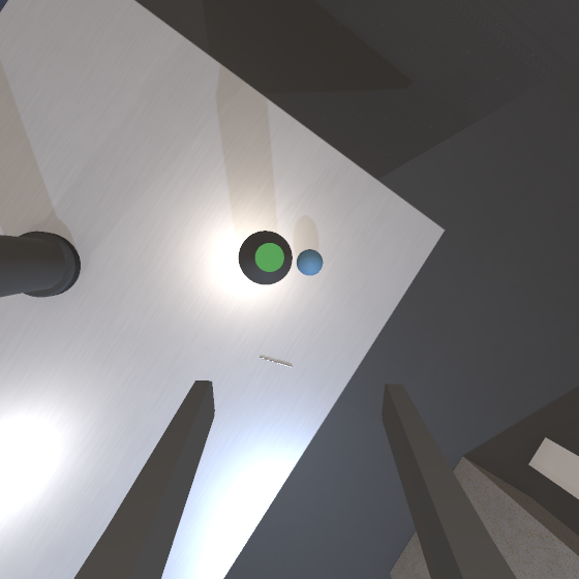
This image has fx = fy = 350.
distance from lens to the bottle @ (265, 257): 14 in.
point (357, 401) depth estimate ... 60 in
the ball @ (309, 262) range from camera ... 20 in
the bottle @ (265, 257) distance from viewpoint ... 14 in
